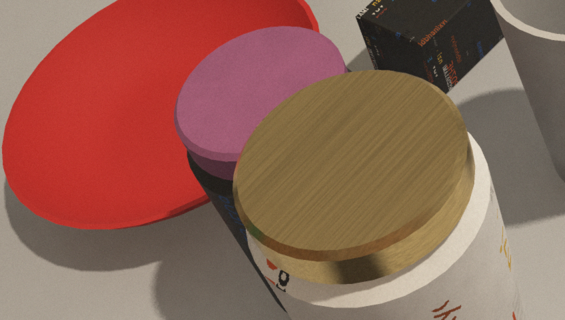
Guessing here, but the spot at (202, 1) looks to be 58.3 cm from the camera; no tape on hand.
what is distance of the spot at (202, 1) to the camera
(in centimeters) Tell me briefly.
I'd say 52.9 cm.
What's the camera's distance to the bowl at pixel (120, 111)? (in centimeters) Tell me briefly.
Depth: 52.1 cm.
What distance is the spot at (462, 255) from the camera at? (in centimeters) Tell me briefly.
The camera is 24.1 cm from the spot at (462, 255).
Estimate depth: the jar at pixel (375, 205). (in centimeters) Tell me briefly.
23.4 cm or so.
